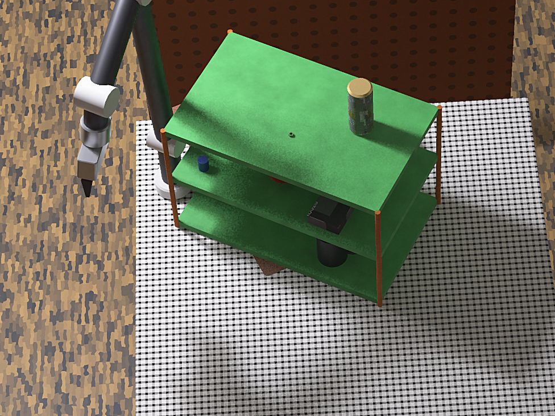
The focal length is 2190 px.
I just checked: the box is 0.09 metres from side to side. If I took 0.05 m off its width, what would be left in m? Going by the figure you gave, it's 0.04 m.
